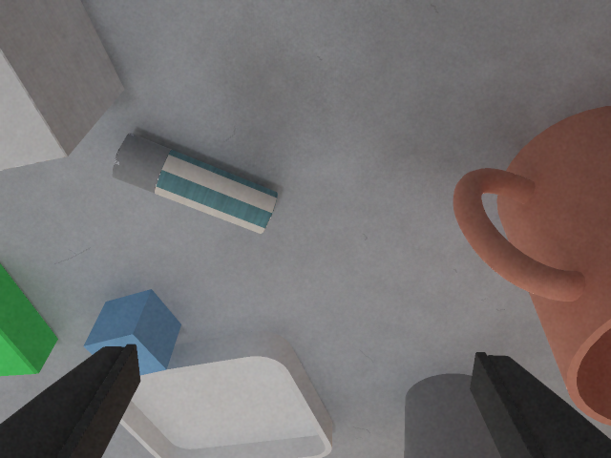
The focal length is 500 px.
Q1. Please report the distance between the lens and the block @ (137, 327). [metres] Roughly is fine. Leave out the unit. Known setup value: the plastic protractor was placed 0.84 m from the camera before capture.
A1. 0.26

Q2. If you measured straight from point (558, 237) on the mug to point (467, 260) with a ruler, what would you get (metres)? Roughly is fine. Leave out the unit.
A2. 0.08

